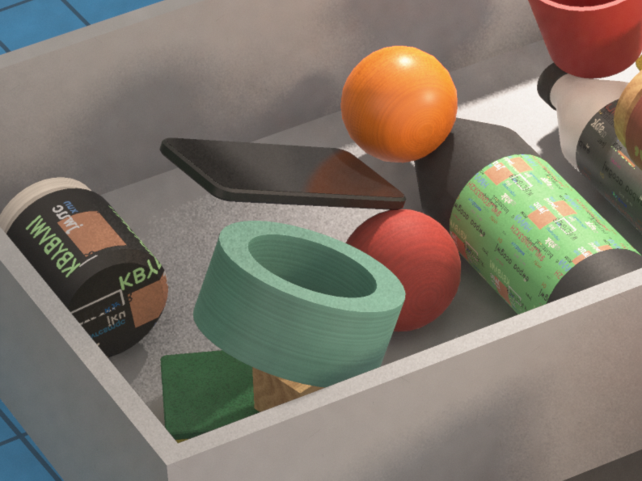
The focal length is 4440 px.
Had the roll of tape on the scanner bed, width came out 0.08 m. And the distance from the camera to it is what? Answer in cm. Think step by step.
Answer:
Real span ≈ 8.0 cm (given)
Edge pixels: (206, 272), (391, 337)
Span in pixels = √((391 - 206)² + (337 - 272)²) = 196 px
Depth = focal length · real span / span in pixels = 4440 · 8.0 / 196 = 181.2 cm
